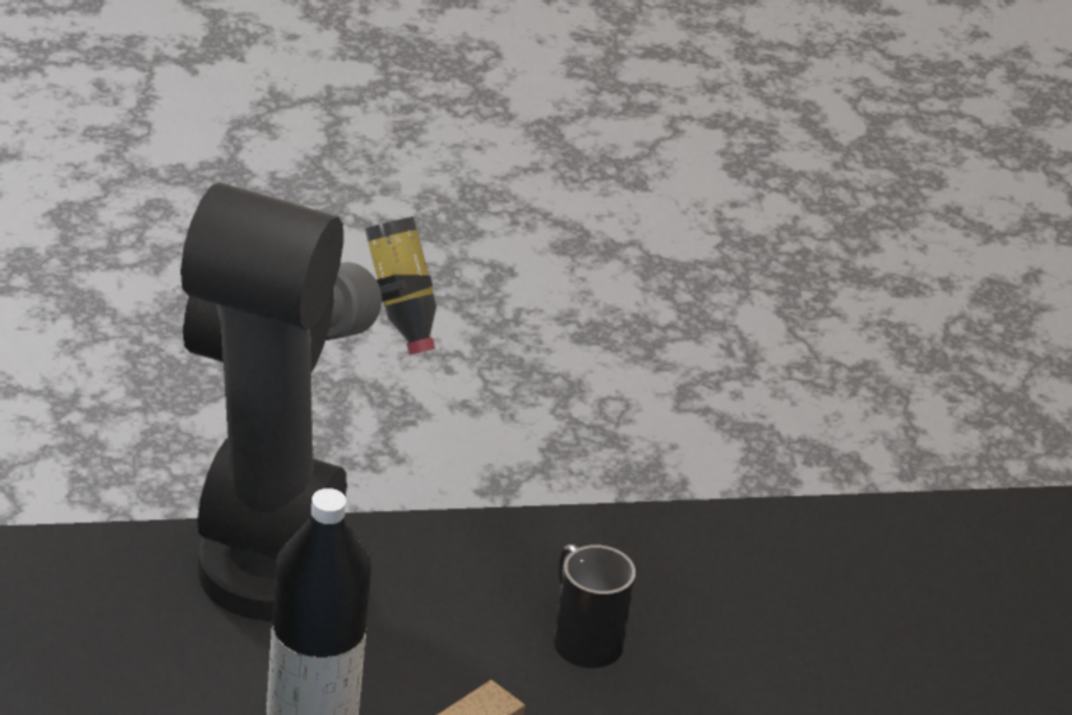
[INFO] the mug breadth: 0.07 m.
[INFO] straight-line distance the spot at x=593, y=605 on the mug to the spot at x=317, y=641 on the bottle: 0.33 m.
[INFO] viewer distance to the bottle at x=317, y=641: 3.09 m.
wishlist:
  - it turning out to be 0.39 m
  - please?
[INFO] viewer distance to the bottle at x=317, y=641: 3.09 m.
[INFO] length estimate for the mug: 0.12 m.
